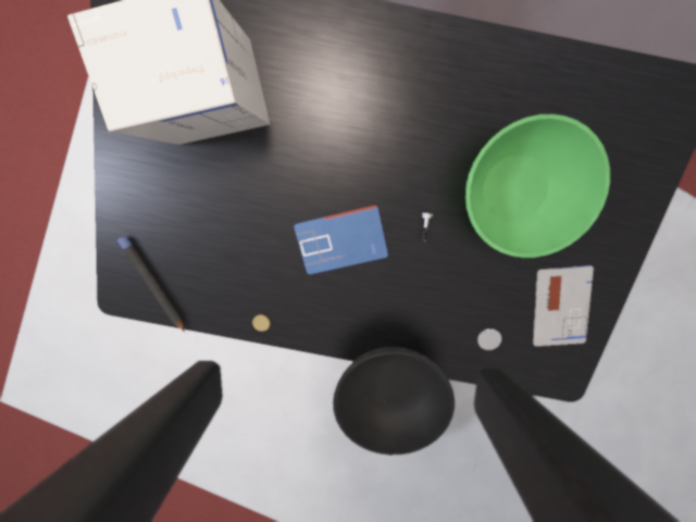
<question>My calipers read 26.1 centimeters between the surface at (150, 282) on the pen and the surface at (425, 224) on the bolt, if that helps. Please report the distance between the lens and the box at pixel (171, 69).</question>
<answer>18.4 centimeters</answer>
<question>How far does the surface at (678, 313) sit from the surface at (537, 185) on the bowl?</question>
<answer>19 centimeters</answer>
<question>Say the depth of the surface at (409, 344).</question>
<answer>30.9 centimeters</answer>
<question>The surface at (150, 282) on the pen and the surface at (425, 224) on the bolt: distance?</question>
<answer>26.1 centimeters</answer>
